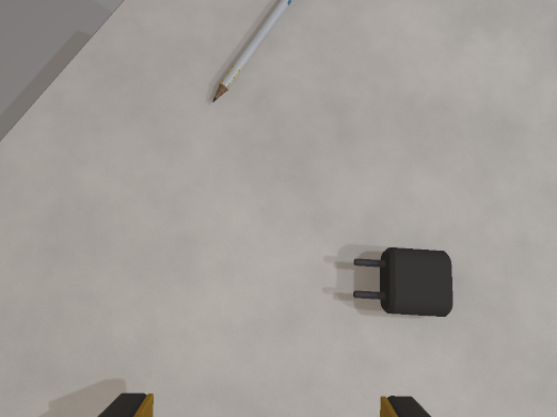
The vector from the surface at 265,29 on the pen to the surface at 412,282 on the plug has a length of 7.6 inches.
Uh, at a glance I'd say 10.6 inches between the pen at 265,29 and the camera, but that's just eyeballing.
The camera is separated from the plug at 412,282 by 9.8 inches.
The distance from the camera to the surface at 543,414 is 10.3 inches.
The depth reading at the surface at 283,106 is 11.4 inches.
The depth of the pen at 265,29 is 11.5 inches.
